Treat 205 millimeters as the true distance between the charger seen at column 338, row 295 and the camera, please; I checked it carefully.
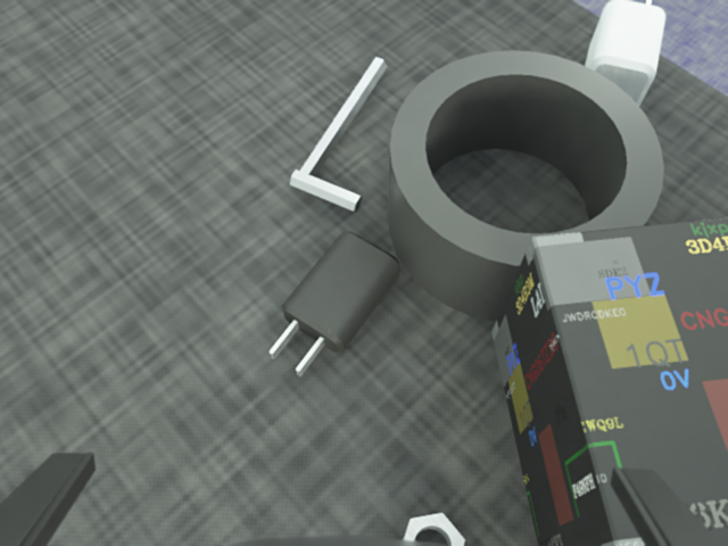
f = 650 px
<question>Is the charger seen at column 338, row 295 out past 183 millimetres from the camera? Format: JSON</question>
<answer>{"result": true}</answer>
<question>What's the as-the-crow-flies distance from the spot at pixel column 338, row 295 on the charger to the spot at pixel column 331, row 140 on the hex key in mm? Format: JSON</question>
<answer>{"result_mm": 69}</answer>
